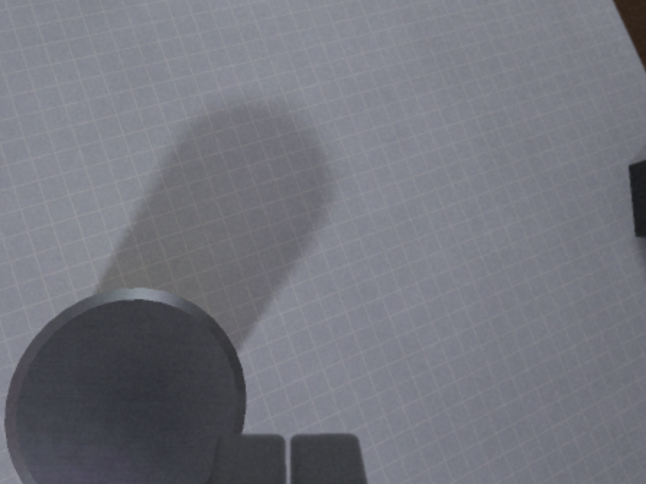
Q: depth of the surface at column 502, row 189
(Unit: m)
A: The depth is 0.358 meters.
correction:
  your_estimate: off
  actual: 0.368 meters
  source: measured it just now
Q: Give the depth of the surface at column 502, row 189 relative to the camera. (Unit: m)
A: It's 0.368 meters.
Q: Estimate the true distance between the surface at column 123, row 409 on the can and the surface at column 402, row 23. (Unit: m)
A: Straight line: 0.303 meters.
